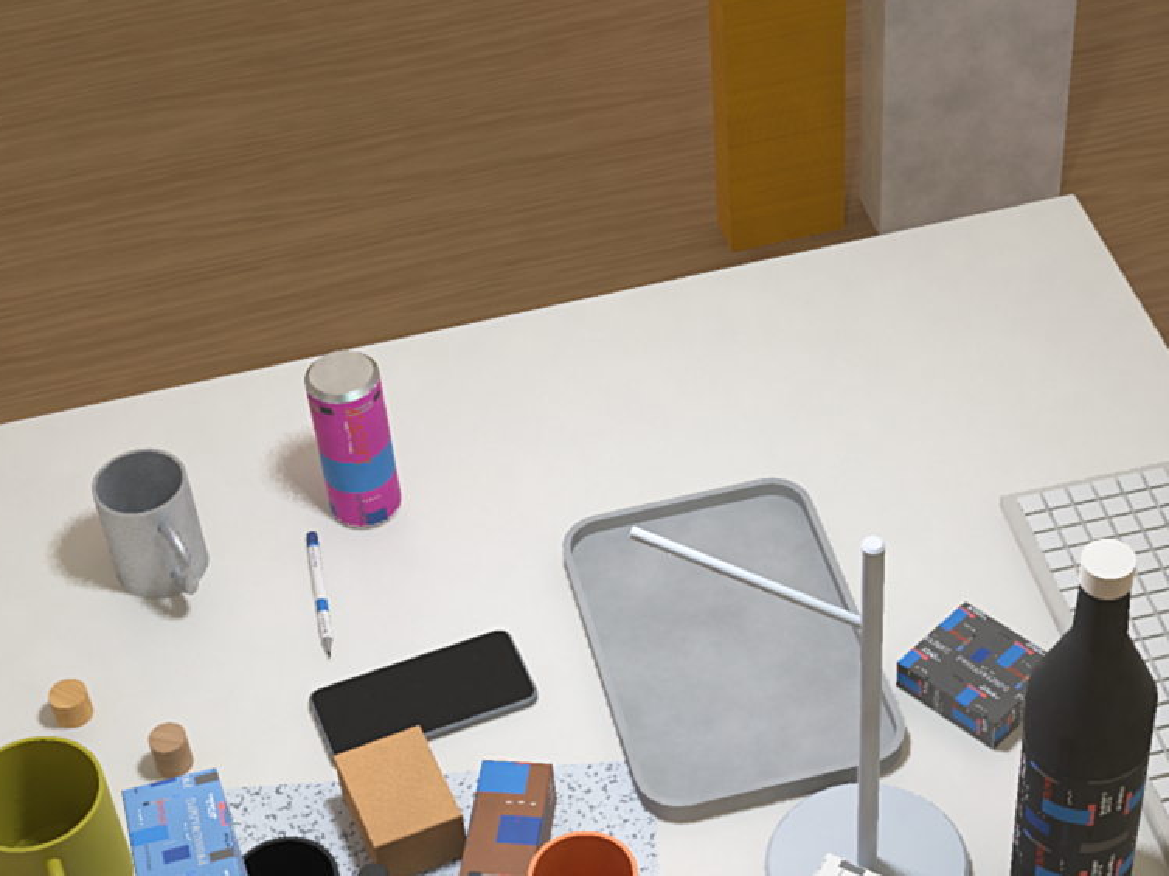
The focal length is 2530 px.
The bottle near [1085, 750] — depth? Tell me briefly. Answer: Close to 1.46m.
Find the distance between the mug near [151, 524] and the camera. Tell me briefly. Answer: Roughly 1.76m from the viewpoint.
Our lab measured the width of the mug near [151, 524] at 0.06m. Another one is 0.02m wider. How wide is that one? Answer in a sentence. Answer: That would be 0.08m.
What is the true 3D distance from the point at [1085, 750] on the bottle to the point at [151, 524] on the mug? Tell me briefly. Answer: Straight line: 0.64m.
